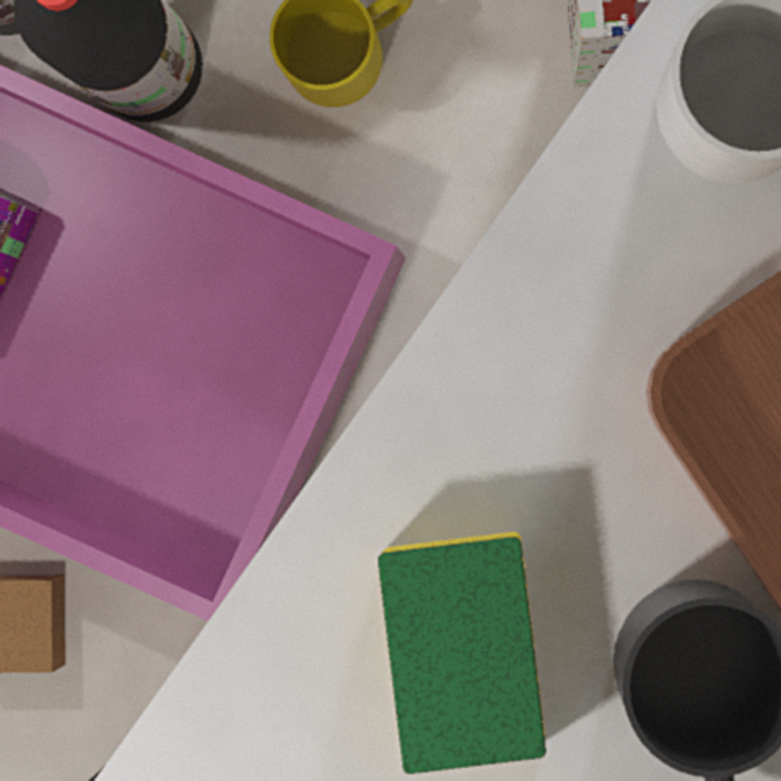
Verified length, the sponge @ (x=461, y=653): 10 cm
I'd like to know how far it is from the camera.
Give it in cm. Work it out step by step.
Real size = 10.0 cm, as given
Edge pixels: (448, 541), (475, 765)
Size in the image = √((475 - 448)² + (765 - 541)²) = 226 px
Focal length ≈ 2000 px
Distance from the camera = focal length · real size / size in the image = 2000 · 10.0 / 226 = 88.5 cm
